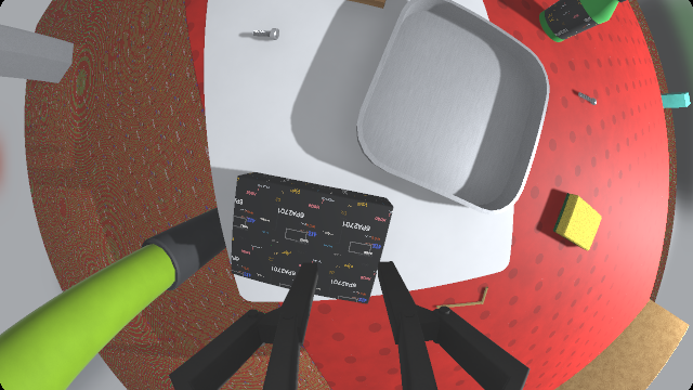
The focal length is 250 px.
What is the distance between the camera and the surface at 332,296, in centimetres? 25.5 cm.
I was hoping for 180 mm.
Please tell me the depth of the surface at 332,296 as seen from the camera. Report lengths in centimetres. 25.5 cm.
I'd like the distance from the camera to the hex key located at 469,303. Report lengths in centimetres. 30.8 cm.
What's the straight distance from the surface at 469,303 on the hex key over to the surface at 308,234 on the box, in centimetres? 26.1 cm.
